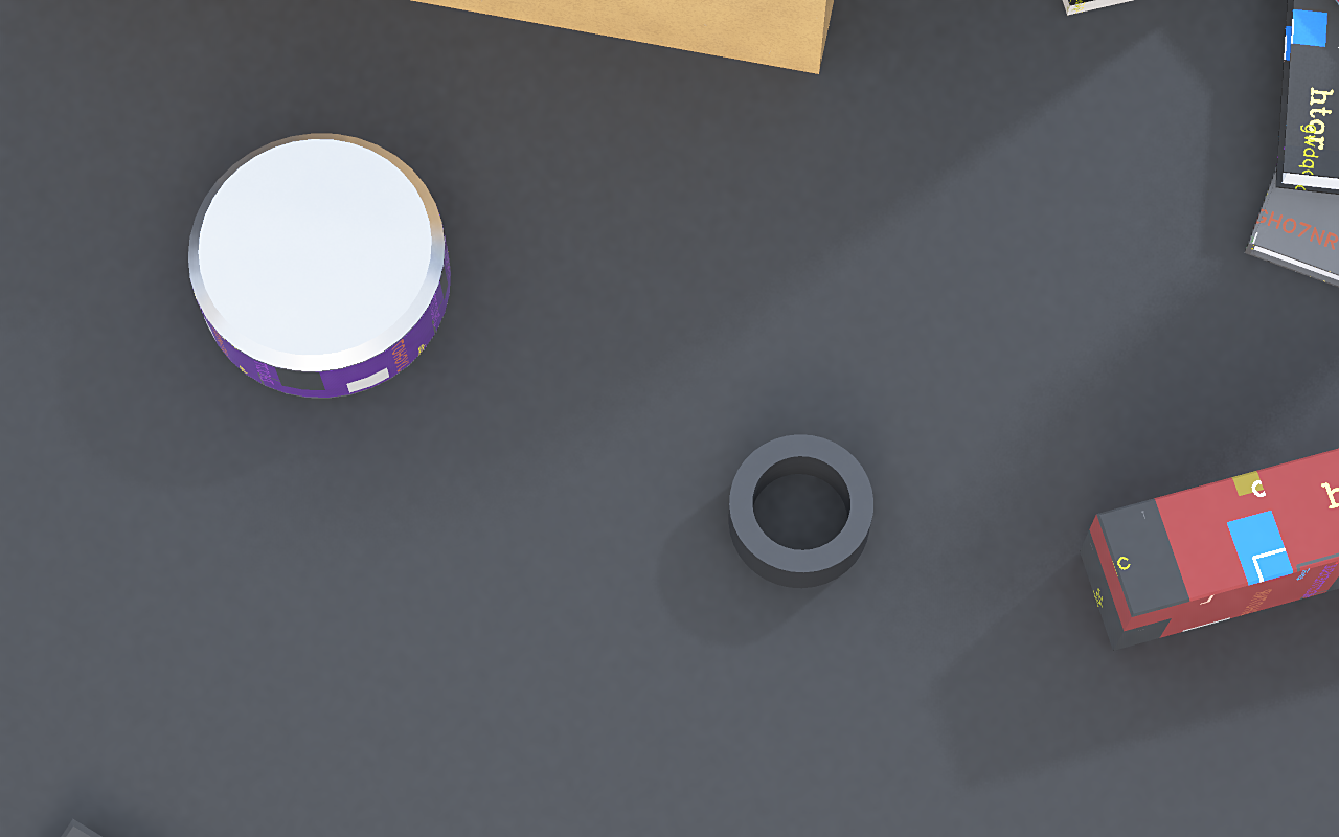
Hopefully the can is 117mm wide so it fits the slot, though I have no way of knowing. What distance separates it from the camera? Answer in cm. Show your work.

True size: about 8.4 cm
Endpoints: (198, 302), (442, 229)
Apparent size = sqrt((442 - 198)^2 + (302 - 229)^2) = 255 px
Focal length: about 2950 px
Depth = focal length * true size / apparent size = 2950 * 8.4 / 255 = 97.2 cm
